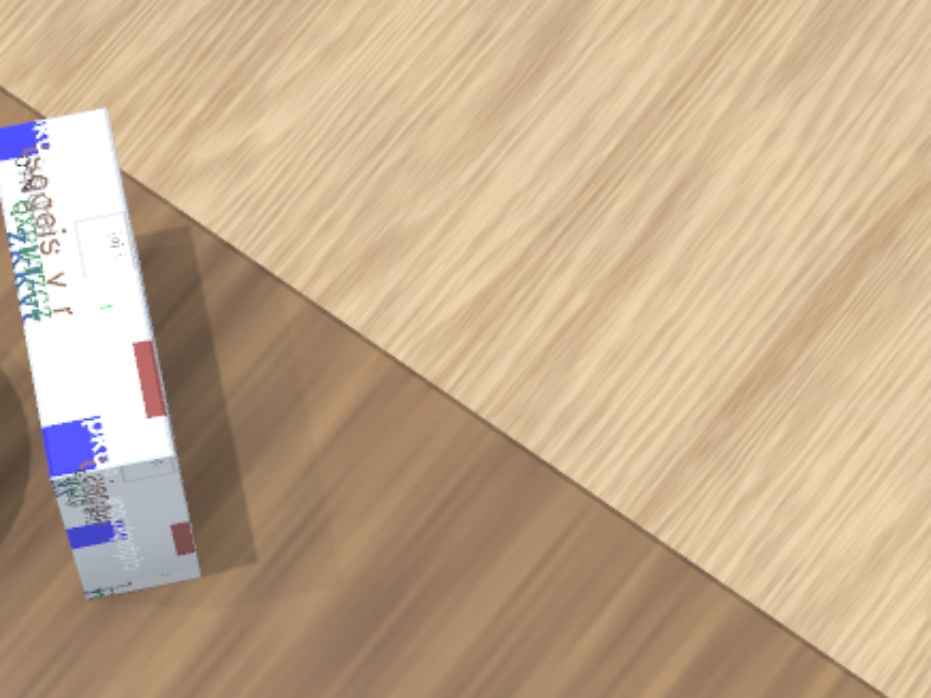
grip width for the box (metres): 0.027
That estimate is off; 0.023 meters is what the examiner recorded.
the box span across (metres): 0.023
